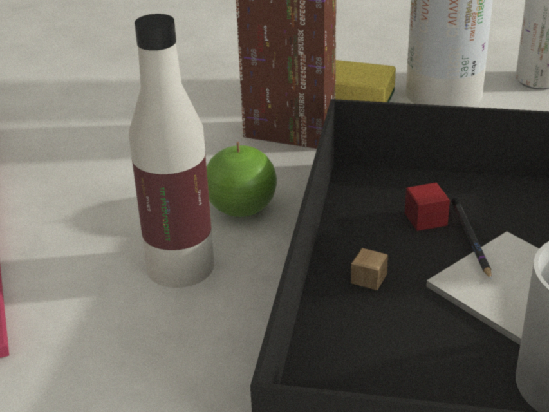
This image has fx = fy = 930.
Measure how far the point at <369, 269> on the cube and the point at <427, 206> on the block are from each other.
About 102 mm.
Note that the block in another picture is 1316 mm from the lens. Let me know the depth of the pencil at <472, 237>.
About 820 mm.
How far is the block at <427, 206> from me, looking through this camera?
About 837 mm.
